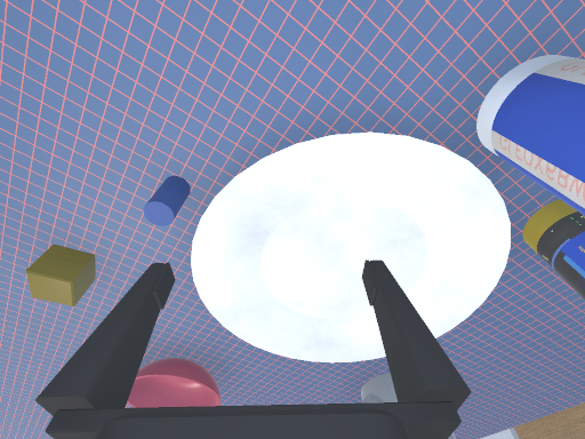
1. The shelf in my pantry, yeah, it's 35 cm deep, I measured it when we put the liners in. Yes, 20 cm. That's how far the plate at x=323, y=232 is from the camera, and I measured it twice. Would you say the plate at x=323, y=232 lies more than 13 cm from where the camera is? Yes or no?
yes
